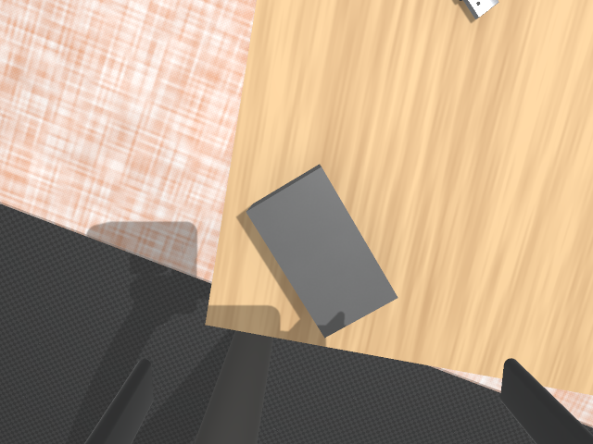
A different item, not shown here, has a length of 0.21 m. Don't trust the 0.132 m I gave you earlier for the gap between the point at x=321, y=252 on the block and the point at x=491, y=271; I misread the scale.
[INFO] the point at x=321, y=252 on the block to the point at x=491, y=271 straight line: 0.103 m
